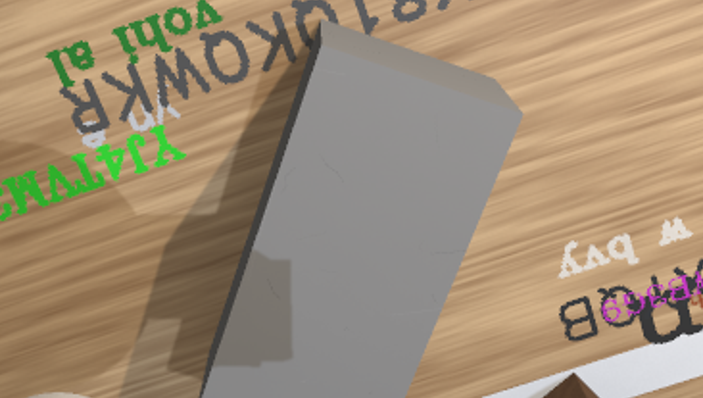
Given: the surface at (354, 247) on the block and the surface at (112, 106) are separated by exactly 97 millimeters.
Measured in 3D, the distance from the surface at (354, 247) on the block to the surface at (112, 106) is 97 millimeters.
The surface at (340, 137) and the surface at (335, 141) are 2 millimeters apart.
